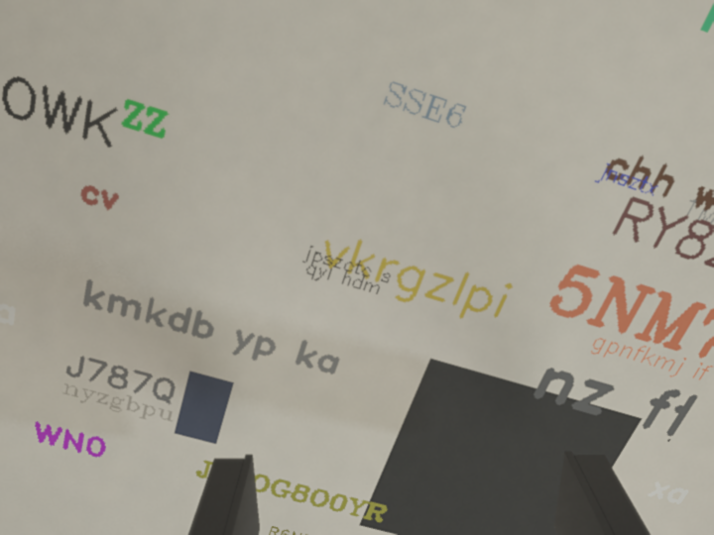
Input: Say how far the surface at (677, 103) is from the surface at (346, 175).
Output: 2.6 inches
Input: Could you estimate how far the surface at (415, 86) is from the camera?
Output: 4.5 inches
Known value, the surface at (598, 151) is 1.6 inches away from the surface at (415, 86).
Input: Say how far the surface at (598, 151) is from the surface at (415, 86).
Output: 1.6 inches
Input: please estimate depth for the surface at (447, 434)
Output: 5.9 inches
